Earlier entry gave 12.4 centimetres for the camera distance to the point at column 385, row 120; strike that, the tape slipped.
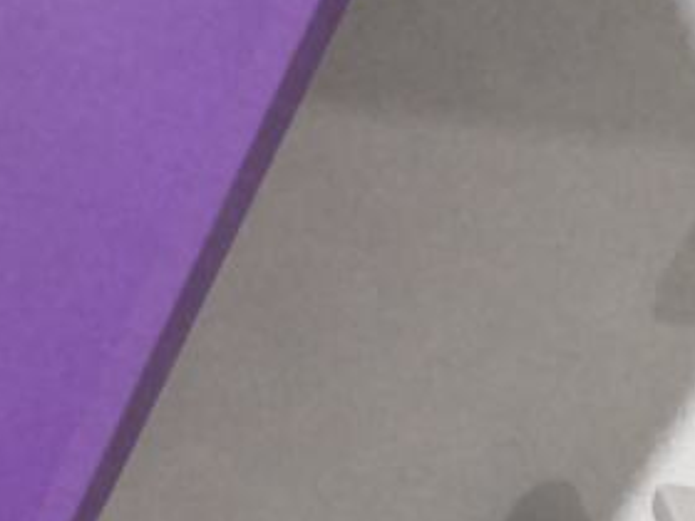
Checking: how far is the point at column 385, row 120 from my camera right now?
12.6 centimetres
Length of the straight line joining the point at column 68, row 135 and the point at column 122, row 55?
1.1 centimetres
